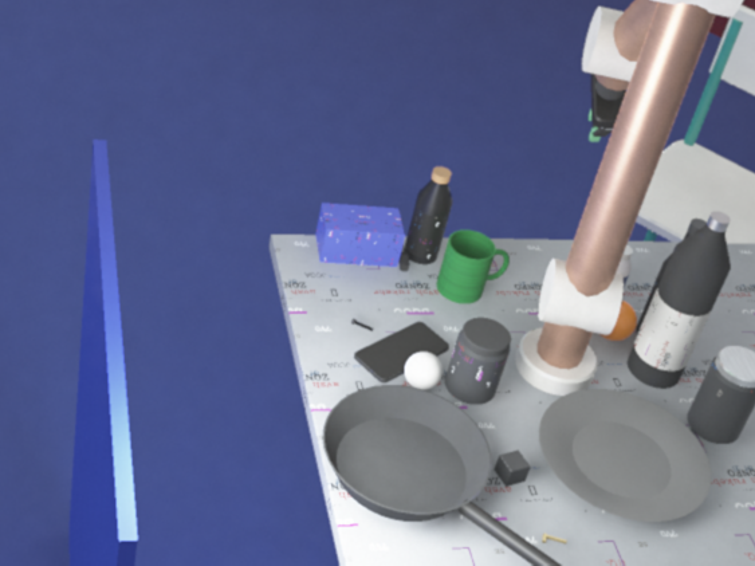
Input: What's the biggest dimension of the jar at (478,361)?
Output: 0.13 m
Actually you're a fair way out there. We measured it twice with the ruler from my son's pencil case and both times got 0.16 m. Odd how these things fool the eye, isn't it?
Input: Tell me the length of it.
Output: 0.16 m
